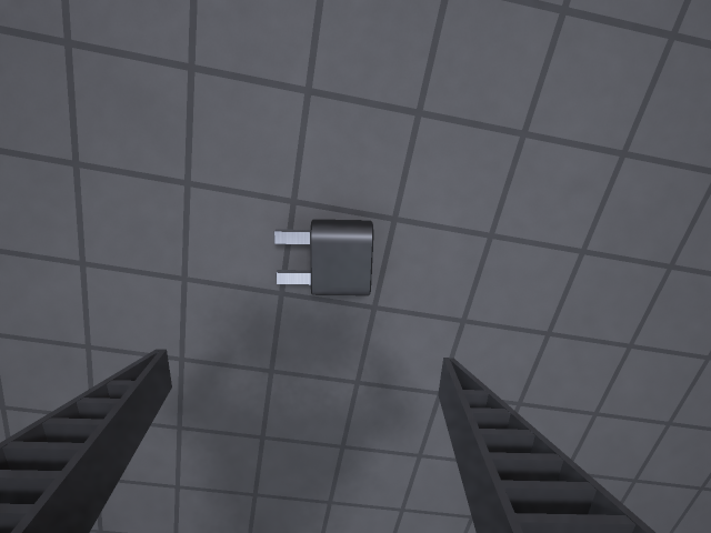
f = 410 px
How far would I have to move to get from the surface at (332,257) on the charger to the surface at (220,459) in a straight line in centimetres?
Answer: 17
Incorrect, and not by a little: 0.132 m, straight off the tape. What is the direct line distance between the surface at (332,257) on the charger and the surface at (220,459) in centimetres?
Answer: 13.2
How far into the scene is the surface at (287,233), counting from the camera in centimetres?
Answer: 15.9
